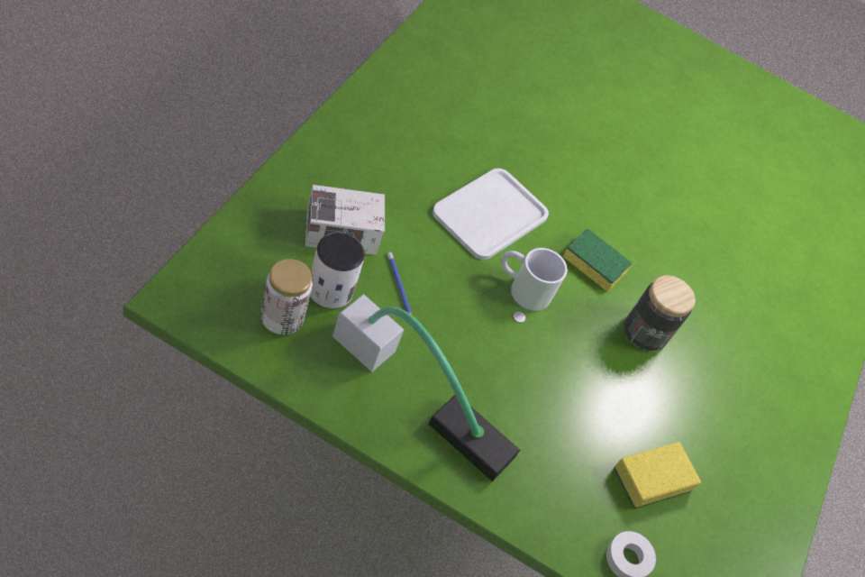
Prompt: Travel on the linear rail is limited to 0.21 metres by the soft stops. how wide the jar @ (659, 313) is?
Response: 0.08 metres or so.

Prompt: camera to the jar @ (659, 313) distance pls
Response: It's roughly 1.63 metres from the lens.

